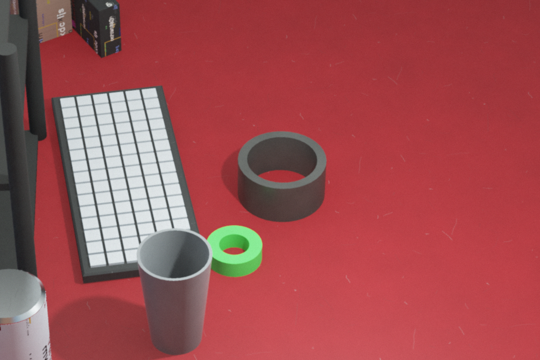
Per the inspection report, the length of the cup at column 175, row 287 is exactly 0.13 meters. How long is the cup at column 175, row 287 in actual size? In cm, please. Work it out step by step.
Real size = 13.0 cm, as given
There's nothing to calculate: the length is 13.0 cm.
